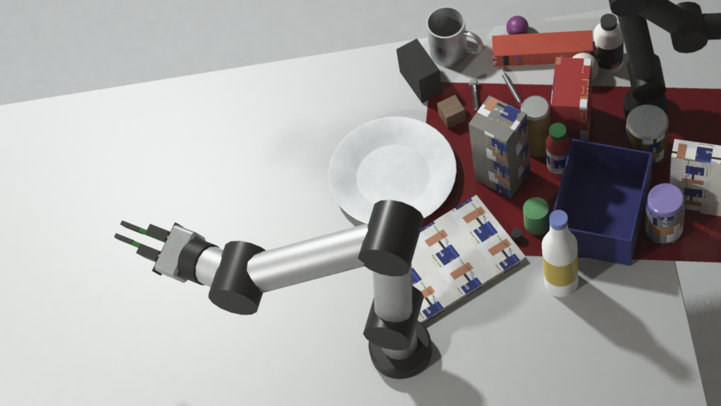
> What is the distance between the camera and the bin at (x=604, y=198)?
The camera is 11.4 feet from the bin at (x=604, y=198).
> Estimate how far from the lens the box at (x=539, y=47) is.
I'd say 11.9 feet.
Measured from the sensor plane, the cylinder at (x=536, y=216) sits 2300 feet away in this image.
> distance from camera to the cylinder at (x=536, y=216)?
It looks closer to 11.2 feet, so I'd double-check that 2300 feet.
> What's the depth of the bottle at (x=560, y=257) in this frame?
It's roughly 10.7 feet from the lens.
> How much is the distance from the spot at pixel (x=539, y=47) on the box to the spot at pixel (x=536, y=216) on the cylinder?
roughly 1.2 feet
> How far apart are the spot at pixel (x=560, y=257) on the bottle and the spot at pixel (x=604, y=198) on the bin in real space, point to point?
Close to 0.8 feet.
